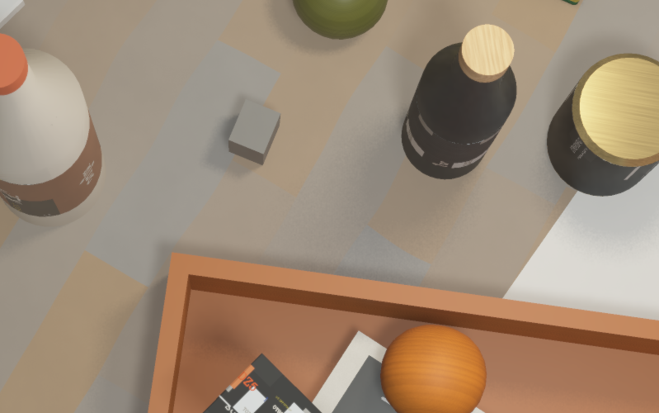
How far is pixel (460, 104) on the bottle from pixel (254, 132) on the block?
about 0.179 m

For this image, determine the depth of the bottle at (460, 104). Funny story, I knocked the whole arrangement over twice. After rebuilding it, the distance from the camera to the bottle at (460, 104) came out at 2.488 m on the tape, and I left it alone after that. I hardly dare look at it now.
2.488 m

